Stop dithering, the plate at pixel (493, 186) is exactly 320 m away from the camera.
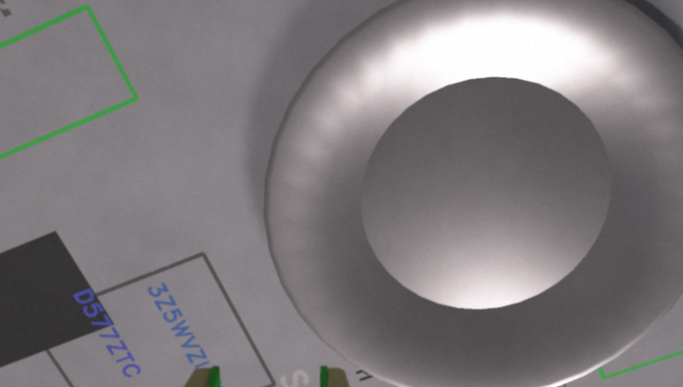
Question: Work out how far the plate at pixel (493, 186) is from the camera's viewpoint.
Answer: 320 m can't be right. It looks like about 320 mm.

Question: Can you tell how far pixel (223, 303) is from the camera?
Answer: 348 mm.

